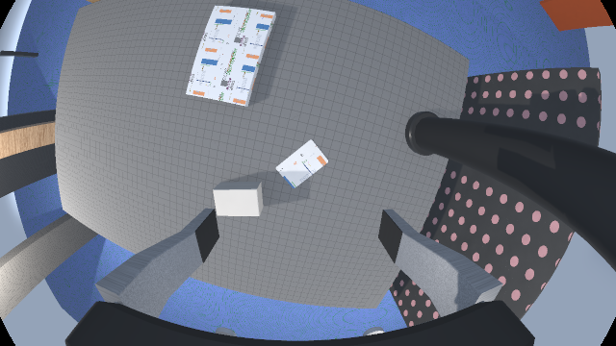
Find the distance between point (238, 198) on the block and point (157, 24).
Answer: 0.427 metres
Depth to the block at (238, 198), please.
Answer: 0.357 metres
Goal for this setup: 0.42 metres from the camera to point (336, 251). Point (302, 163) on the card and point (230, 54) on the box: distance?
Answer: 0.243 metres
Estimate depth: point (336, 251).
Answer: 0.448 metres
